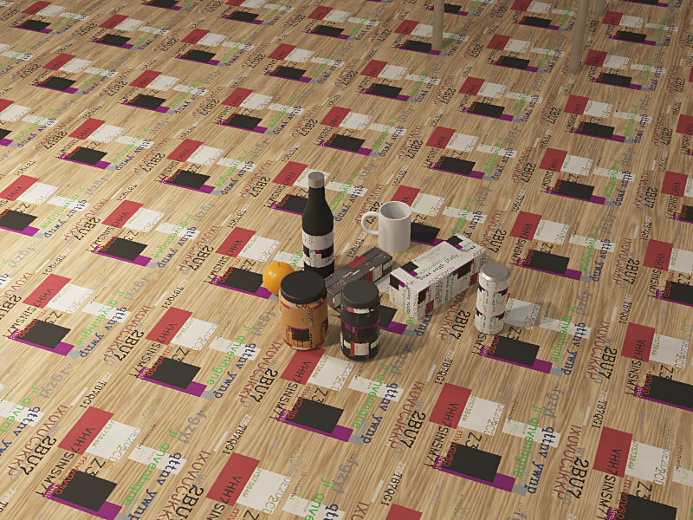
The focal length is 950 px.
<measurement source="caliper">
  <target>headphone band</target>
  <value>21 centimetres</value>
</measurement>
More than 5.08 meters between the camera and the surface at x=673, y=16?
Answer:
No
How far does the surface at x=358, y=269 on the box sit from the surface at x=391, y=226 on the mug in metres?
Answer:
0.12 meters
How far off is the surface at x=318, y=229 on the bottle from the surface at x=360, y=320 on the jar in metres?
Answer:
0.24 meters
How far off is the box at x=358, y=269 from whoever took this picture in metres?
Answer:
1.83 meters
